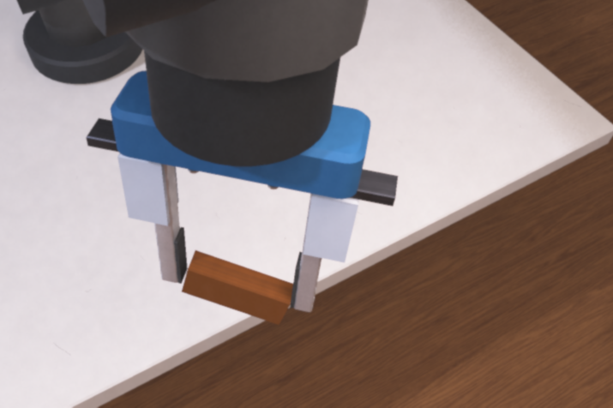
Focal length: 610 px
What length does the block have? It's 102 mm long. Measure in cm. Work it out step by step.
Actual size = 10.2 cm (from the question)
There's nothing to calculate: the length is 10.2 cm.
